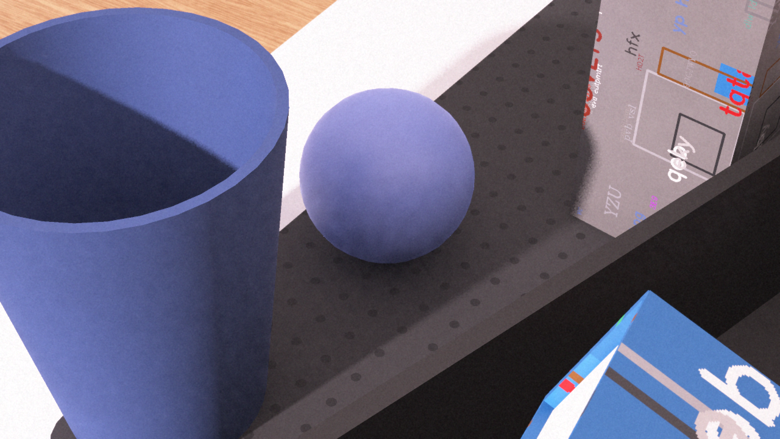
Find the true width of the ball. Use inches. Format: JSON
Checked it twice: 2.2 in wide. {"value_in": 2.2}
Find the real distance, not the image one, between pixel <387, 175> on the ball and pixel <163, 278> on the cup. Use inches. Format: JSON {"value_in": 4.1}
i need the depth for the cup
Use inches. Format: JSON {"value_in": 10.3}
